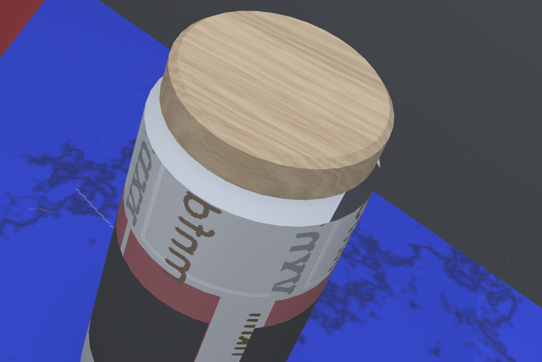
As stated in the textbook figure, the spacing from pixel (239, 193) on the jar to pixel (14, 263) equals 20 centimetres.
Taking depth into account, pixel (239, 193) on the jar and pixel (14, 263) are 20 centimetres apart.
